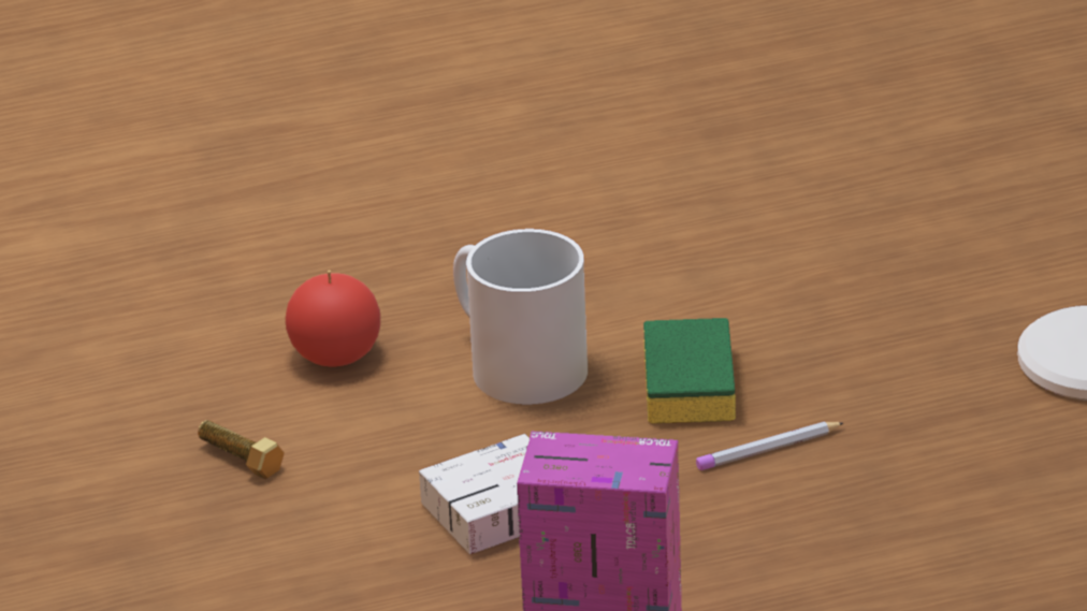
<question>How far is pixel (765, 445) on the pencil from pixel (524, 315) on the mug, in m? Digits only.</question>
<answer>0.2</answer>
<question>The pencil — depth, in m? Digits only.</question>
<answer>2.79</answer>
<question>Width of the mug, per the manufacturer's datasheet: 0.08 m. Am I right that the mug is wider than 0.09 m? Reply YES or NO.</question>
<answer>NO</answer>
